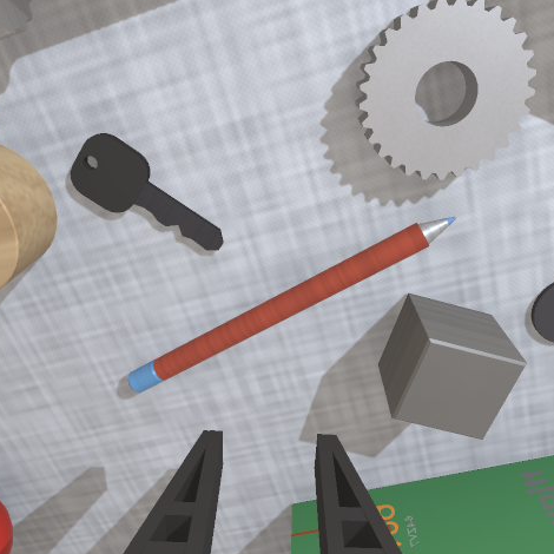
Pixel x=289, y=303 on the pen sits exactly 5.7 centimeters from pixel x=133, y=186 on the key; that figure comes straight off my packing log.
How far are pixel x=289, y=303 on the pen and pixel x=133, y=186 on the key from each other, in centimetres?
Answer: 5.7
